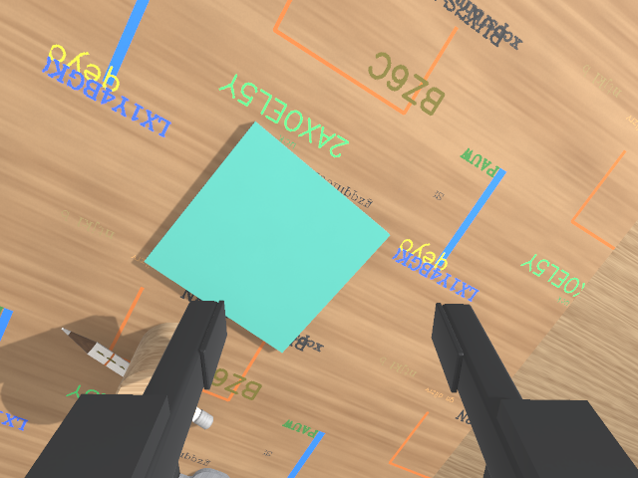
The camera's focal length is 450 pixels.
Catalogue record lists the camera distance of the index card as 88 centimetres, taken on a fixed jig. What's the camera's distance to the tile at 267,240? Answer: 23.4 centimetres
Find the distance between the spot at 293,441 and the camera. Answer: 28.5 centimetres
